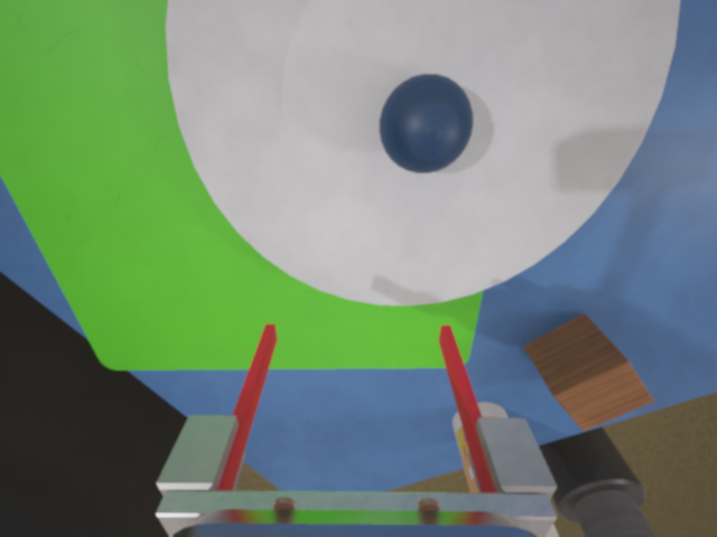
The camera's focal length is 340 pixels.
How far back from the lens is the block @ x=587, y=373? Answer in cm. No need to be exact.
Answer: Depth: 23cm.
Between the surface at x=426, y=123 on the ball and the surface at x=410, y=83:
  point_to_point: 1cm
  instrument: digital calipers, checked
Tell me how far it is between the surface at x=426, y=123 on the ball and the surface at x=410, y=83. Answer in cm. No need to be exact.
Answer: 1cm, as you mentioned.
